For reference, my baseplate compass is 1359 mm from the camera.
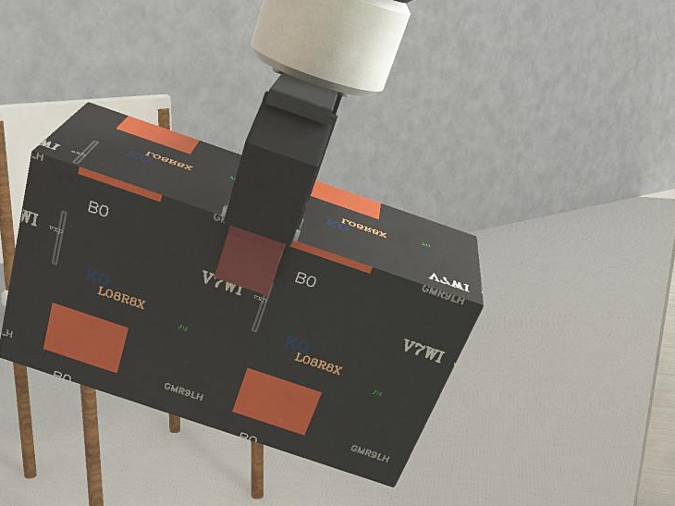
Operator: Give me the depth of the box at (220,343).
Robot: 371 mm.
